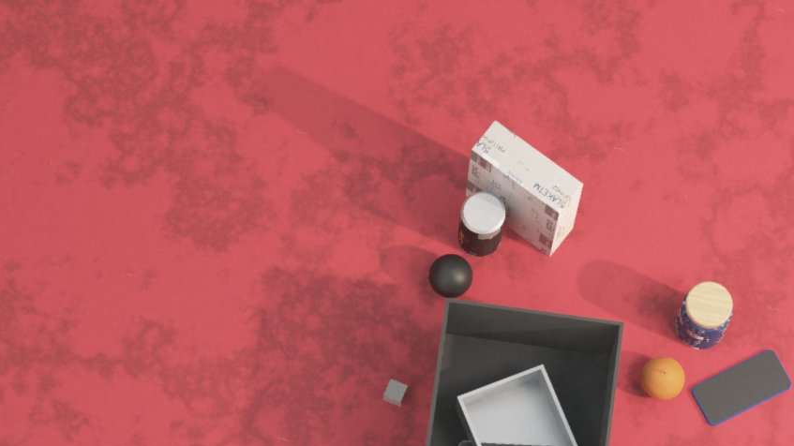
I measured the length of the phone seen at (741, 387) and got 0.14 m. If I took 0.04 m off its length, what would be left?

0.1 m

